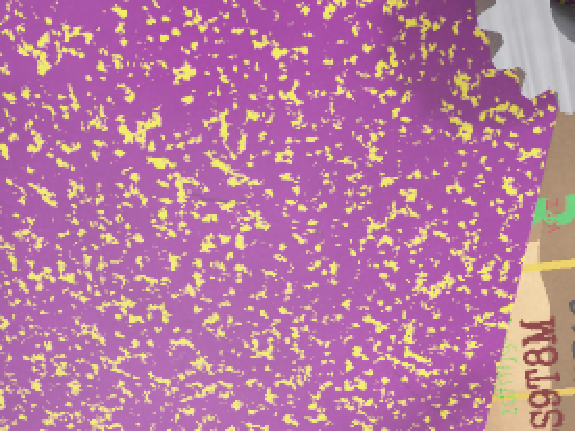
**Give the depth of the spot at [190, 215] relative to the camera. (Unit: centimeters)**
15.8

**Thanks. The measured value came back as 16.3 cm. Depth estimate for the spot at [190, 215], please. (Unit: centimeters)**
16.3

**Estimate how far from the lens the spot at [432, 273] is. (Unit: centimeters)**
16

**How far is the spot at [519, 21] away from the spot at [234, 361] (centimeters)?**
9.8

